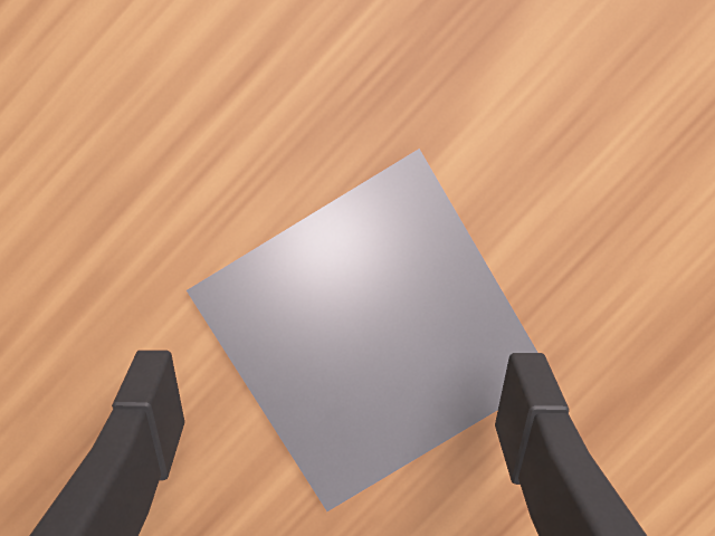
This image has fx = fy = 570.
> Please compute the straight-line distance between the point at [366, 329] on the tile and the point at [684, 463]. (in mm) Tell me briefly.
Straight line: 100 mm.
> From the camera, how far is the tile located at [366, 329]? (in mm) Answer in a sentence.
That's 157 mm.
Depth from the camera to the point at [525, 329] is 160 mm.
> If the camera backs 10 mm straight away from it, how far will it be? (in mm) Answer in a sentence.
Going by the figure you gave, it's 170 mm.
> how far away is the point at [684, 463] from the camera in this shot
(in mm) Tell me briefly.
167 mm from the camera.
